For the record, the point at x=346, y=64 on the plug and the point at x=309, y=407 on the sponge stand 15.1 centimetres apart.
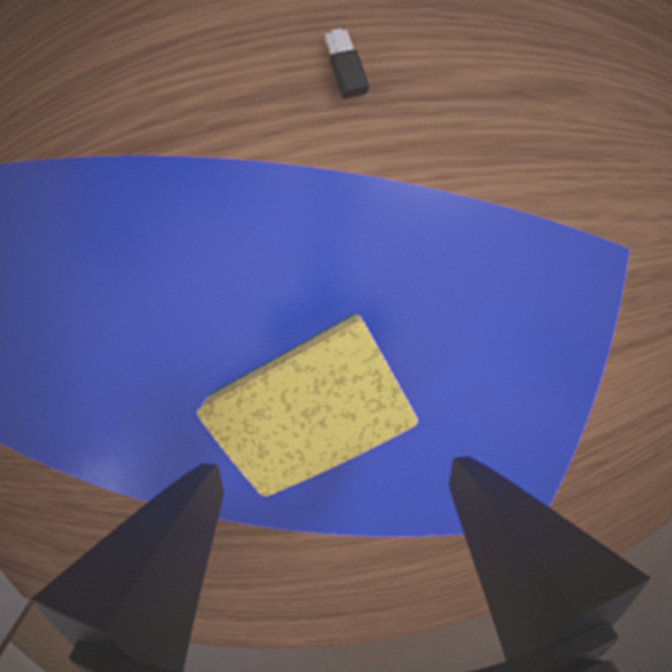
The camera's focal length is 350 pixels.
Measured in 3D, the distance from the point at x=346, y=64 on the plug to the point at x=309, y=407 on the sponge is 15.1 centimetres.
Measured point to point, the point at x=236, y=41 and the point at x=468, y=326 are 18.4 centimetres apart.
